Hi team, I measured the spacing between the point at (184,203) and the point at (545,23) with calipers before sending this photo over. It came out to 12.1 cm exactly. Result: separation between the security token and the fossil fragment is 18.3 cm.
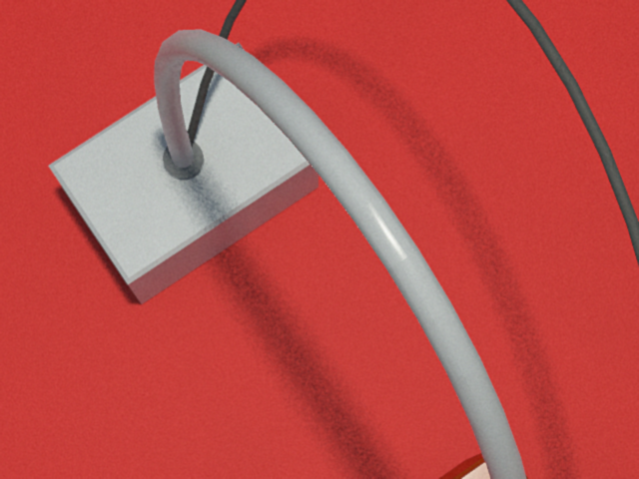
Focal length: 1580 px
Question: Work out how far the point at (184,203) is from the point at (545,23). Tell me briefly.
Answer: 12.1 cm

